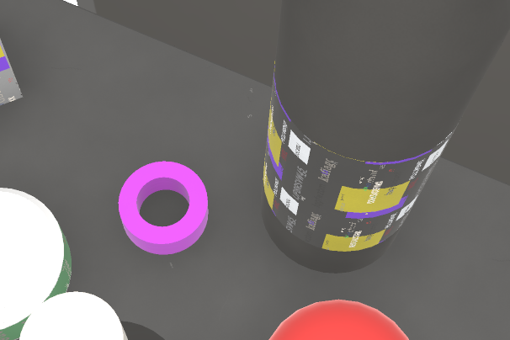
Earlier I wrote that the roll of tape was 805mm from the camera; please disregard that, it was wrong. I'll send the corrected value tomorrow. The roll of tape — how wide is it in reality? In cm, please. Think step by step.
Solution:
Depth ~ 47.4 cm
Edge pixels: (119, 208), (207, 208)
Size in the image = 207 - 119 = 88 px
Focal length ~ 790 px
True size = depth * size in the image / focal length = 47.4 * 88 / 790 = 5.3 cm
